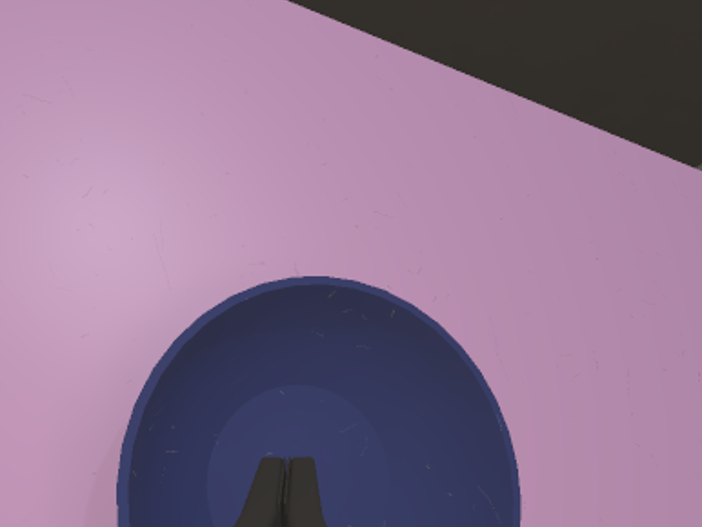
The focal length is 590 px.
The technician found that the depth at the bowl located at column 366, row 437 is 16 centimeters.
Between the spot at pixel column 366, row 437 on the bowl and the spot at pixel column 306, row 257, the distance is 6 centimeters.
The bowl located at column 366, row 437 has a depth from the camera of 16 centimeters.
